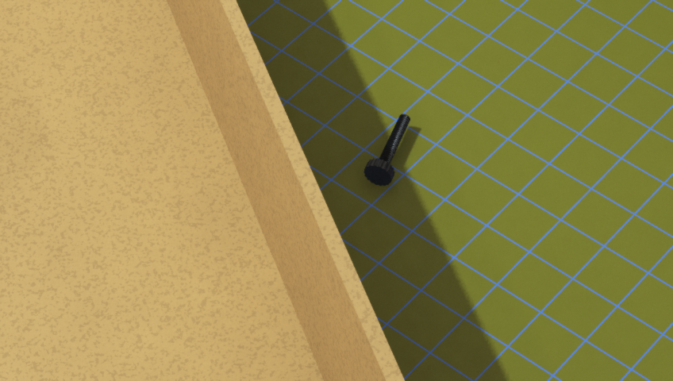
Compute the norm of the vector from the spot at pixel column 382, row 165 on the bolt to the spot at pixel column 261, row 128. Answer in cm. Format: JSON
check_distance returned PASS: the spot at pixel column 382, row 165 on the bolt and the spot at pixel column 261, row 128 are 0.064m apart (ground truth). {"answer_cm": 6.4}
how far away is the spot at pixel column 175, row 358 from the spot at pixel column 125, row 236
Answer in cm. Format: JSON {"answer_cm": 4.8}
